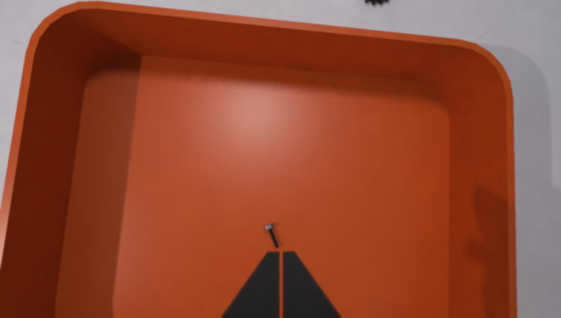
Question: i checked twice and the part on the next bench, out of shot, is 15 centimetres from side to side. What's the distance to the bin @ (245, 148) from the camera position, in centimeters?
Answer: Relative to the camera, the bin @ (245, 148) sits at a depth of 28 centimetres.

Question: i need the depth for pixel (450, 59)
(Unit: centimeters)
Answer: Pixel (450, 59) sits 25.3 centimetres from the camera.

